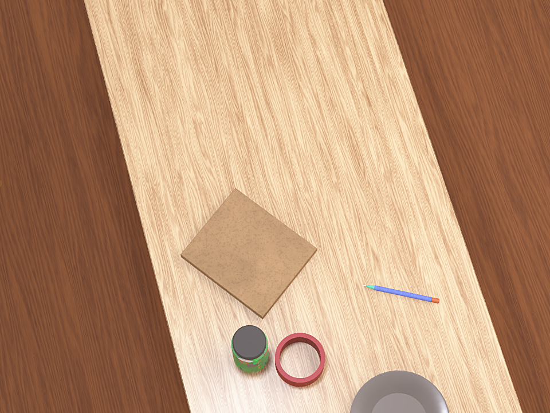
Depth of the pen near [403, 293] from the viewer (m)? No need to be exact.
about 2.3 meters

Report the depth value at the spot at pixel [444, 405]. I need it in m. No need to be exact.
about 2.3 meters

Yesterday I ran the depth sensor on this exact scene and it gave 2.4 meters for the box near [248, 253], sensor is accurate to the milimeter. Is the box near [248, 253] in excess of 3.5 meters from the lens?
no

